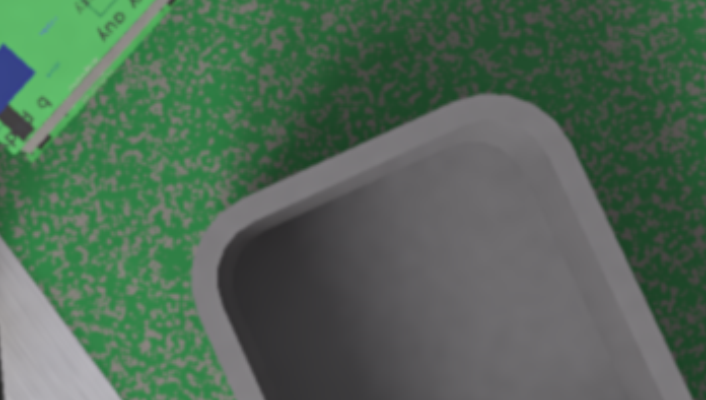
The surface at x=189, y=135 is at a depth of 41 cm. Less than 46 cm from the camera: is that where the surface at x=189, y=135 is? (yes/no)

yes

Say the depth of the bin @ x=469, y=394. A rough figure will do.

around 40 cm

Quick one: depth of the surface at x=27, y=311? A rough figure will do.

around 41 cm

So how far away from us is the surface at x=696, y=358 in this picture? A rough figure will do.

around 41 cm

